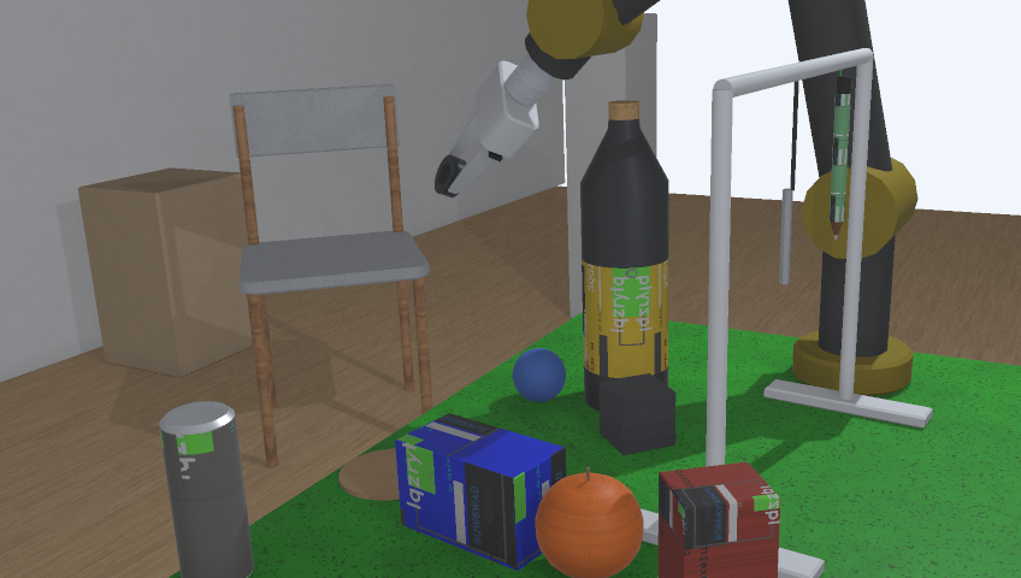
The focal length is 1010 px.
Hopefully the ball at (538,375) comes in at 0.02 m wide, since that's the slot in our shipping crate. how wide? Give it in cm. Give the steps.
Depth ≈ 105.2 cm
Endpoints: (513, 375), (565, 375)
Size in the image = 565 - 513 = 52 px
Actual size = depth × size in the image / focal length = 105.2 × 52 / 1010 = 5.4 cm
